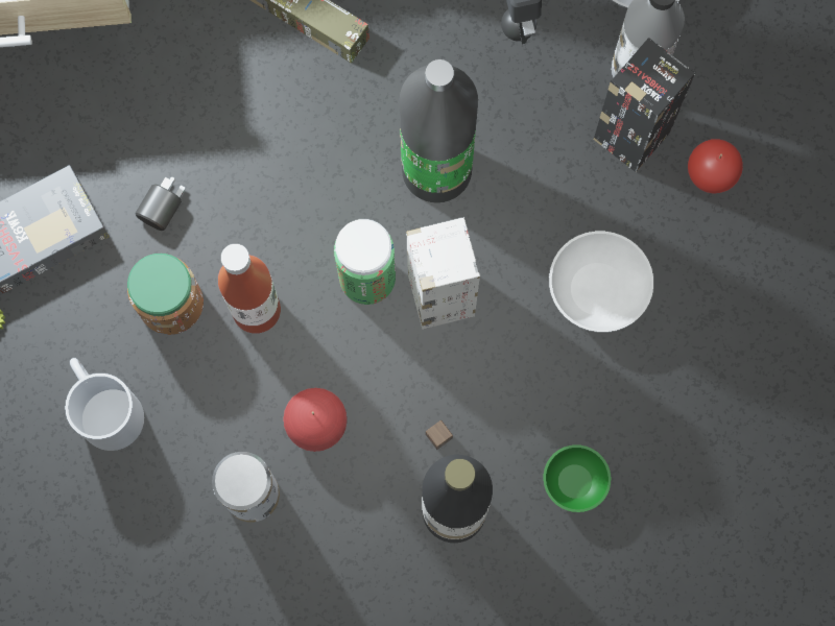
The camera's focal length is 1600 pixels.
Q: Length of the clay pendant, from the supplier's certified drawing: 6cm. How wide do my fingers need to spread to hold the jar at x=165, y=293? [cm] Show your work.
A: Depth ≈ 186.9 cm
Edges: (135, 309), (194, 279)
Span in the image = √((194 − 135)² + (309 − 279)²) = 66 px
Actual span = depth × span in the image / focal length = 186.9 × 66 / 1600 = 7.7 cm
